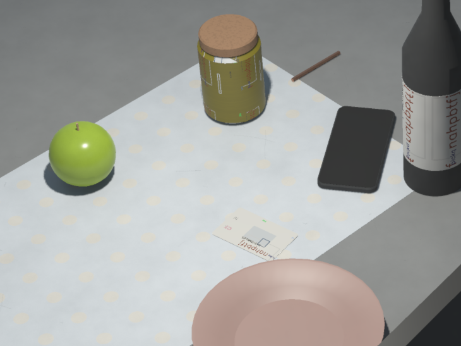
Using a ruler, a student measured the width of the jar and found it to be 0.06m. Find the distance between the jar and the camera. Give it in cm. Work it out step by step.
Physical span ≈ 6.0 cm (from the question)
Endpoints: (200, 72), (262, 65)
Apparent span = sqrt((262 - 200)^2 + (72 - 65)^2) = 62 px
Focal length ≈ 1700 px
Depth = focal length * physical span / apparent span = 1700 * 6.0 / 62 = 164.5 cm
